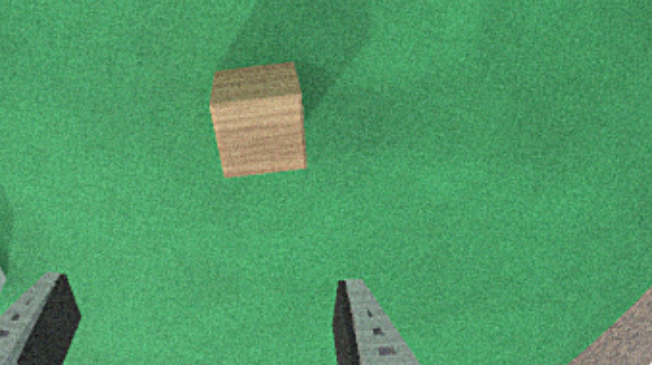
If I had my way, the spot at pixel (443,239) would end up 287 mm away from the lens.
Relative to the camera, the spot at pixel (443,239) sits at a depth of 235 mm.
